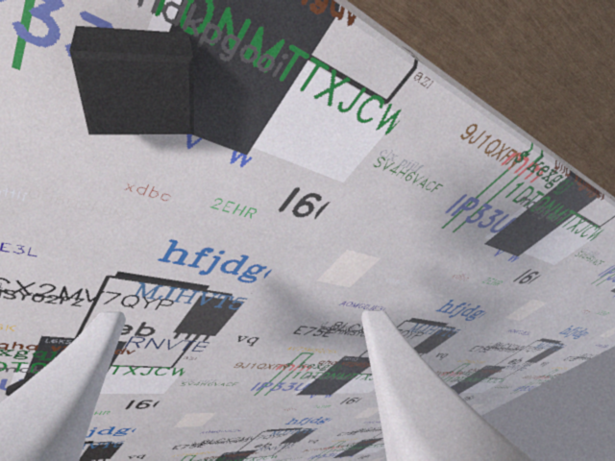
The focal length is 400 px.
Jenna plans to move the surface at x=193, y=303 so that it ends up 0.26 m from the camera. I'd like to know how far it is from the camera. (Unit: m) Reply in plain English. The range from the camera to the surface at x=193, y=303 is 0.206 m.
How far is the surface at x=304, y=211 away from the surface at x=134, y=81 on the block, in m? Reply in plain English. Going straight from the surface at x=134, y=81 on the block to the surface at x=304, y=211 covers 0.094 m.
